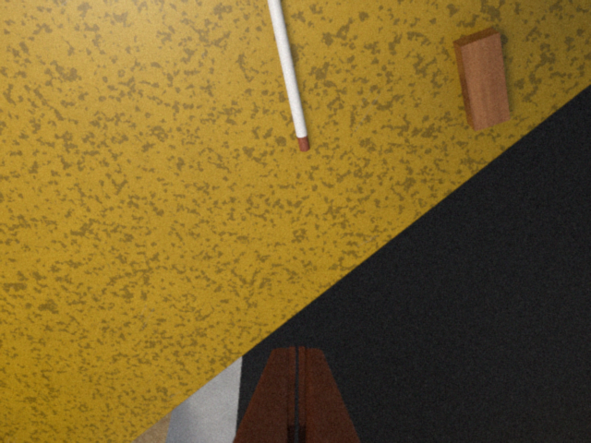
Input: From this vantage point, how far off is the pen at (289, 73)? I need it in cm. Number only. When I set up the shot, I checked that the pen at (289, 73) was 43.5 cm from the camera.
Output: 43.5
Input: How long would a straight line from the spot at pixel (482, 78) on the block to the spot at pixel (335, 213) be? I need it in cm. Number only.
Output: 20.2
